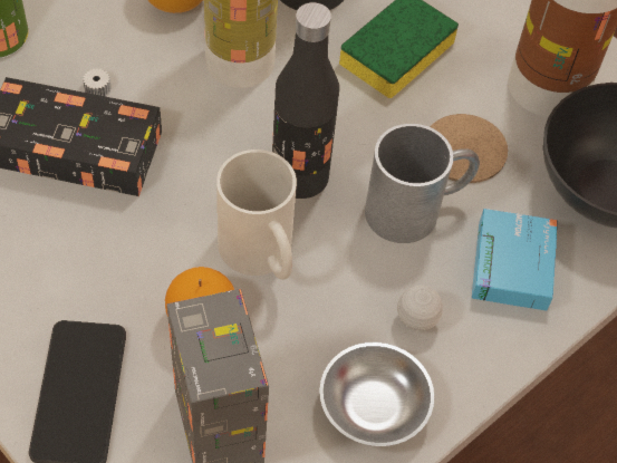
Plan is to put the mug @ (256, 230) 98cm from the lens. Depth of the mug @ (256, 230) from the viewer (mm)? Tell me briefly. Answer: Around 1068 millimeters.
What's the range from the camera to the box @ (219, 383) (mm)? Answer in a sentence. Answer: That's 889 millimeters.
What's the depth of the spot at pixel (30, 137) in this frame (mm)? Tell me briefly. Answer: Around 1161 millimeters.
